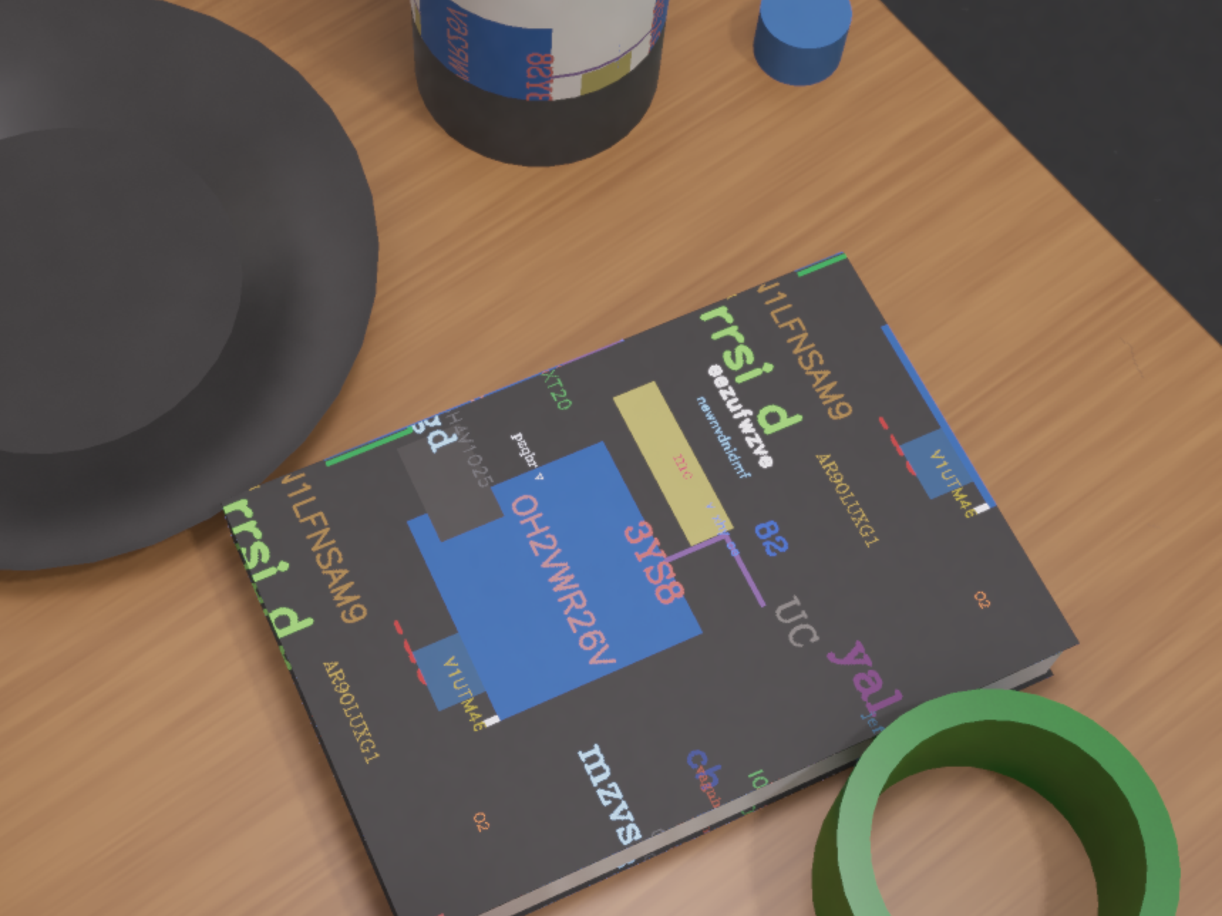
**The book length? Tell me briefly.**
It's 21.7cm long.

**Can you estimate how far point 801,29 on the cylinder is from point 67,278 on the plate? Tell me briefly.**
Just about 26.8cm.

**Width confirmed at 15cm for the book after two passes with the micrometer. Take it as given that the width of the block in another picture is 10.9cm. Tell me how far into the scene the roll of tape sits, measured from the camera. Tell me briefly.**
That's 57.4cm.

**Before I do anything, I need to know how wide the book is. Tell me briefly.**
15cm wide.

